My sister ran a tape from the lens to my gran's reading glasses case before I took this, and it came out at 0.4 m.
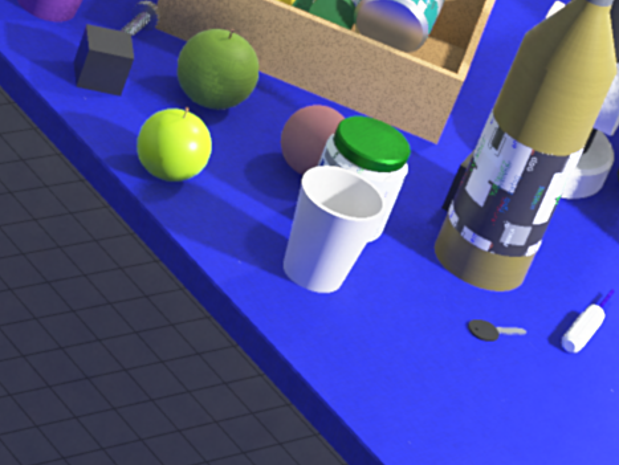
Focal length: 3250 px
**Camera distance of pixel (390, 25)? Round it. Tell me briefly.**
It's roughly 3.1 m from the lens.

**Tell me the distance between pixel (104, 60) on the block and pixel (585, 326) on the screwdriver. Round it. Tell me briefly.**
Looks like 0.5 m.

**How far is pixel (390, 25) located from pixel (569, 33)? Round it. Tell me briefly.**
Roughly 0.3 m in a straight line.

